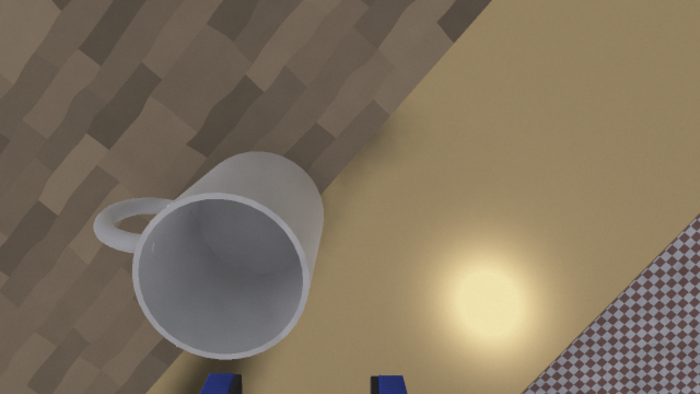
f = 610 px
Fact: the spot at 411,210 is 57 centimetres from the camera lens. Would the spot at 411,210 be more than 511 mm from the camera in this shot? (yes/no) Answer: Yes
